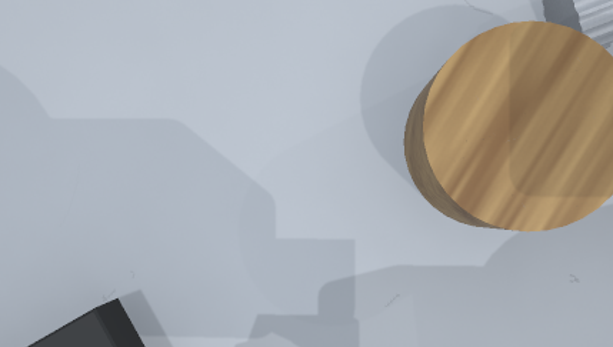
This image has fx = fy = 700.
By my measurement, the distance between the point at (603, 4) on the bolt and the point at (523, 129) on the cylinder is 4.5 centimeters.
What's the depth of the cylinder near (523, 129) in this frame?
17.4 centimeters.
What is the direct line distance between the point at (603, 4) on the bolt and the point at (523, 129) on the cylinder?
4.5 centimeters.
